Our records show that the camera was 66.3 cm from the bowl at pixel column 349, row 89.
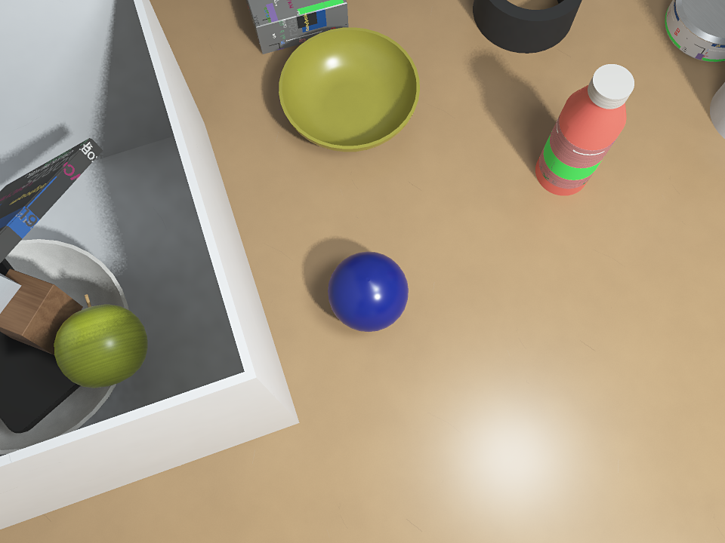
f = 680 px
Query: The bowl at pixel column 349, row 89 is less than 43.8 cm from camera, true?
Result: no
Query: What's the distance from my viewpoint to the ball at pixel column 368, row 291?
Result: approximately 53.3 cm
